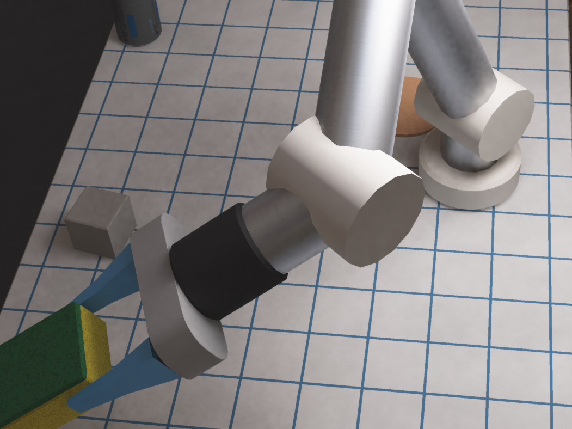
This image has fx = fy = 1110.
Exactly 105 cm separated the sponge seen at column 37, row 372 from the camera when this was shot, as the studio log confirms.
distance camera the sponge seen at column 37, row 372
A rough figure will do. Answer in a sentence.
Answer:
The answer is 105 cm.
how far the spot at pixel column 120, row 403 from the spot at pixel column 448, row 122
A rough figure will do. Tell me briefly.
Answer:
Straight line: 50 cm.
